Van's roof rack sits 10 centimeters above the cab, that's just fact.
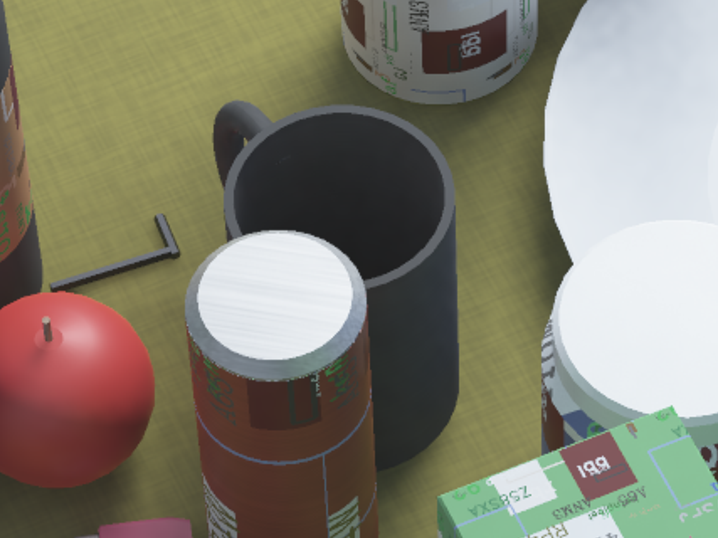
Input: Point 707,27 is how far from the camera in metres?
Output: About 1.57 m.
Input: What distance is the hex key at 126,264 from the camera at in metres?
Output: About 1.53 m.
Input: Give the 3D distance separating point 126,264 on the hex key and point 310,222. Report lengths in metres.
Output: About 0.08 m.
